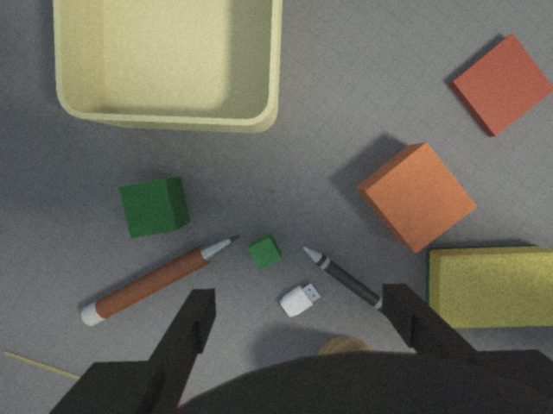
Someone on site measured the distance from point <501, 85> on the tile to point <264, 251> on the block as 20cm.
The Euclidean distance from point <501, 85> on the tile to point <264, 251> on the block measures 20cm.
